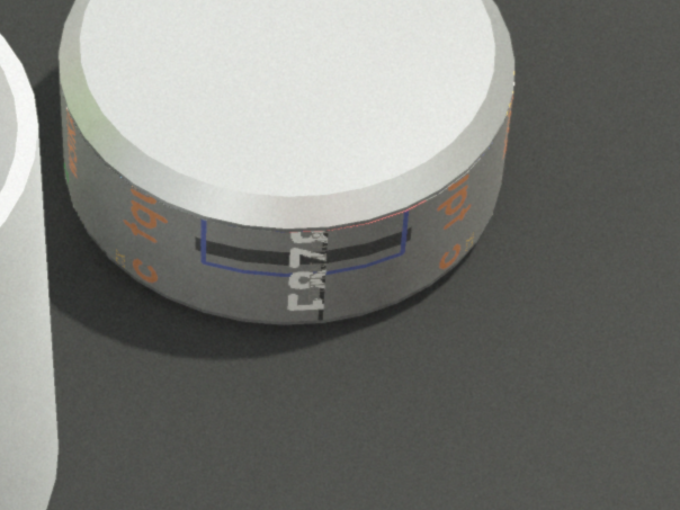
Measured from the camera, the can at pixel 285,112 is 48.8 cm away.
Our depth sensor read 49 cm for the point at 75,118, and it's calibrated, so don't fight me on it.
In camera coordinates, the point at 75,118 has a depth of 49 cm.
